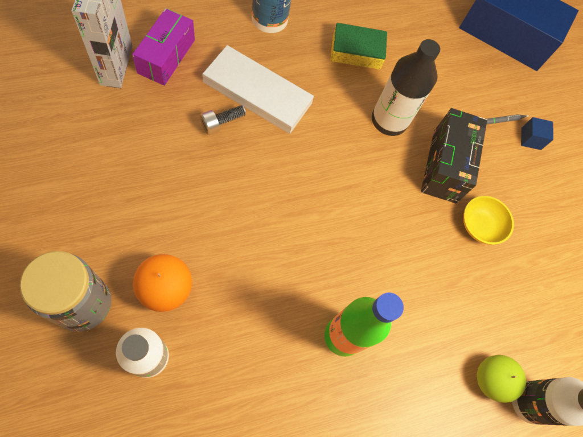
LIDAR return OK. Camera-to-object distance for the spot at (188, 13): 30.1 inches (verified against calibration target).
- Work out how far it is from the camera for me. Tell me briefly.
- That's 30.1 inches.
